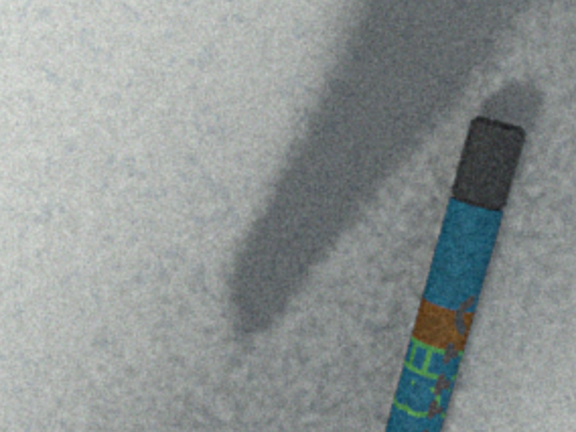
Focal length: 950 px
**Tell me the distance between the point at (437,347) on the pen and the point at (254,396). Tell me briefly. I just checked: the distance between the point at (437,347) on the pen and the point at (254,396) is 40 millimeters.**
40 millimeters

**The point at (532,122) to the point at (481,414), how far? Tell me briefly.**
Straight line: 63 millimeters.

